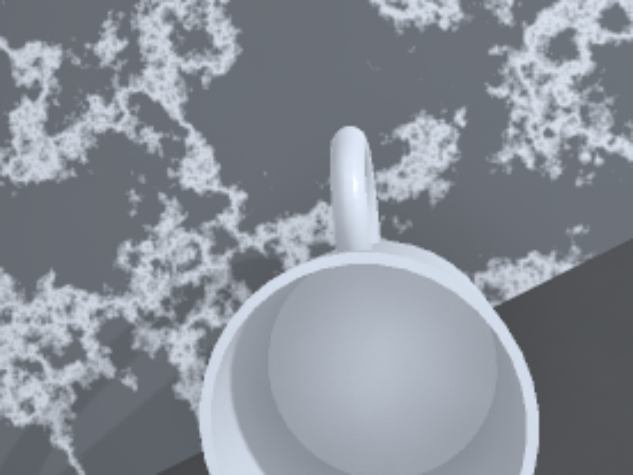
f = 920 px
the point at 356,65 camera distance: 33.2 cm
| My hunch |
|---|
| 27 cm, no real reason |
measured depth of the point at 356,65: 33.2 cm
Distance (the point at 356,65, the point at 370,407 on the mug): 12.2 cm
